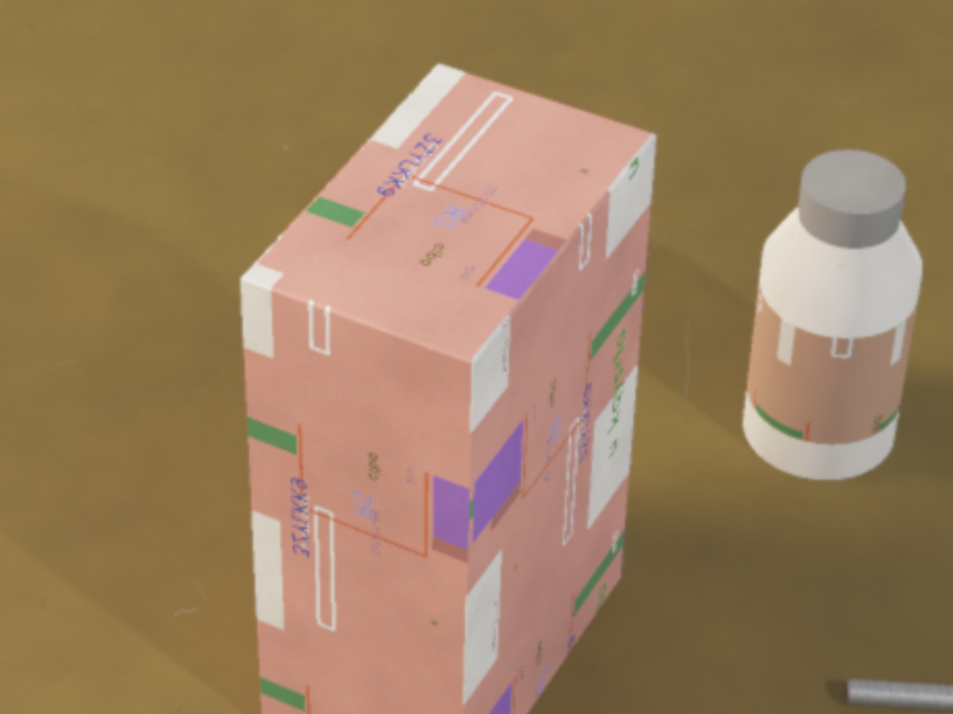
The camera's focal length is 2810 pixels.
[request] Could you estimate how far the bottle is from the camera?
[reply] The bottle sits 0.823 m from the camera.
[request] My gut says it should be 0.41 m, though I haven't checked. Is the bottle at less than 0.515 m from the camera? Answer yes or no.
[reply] no
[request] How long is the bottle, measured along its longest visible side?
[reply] The true length of the bottle, not its pixel size, is 0.105 m.
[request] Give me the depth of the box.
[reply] Relative to the camera, the box sits at a depth of 0.677 m.
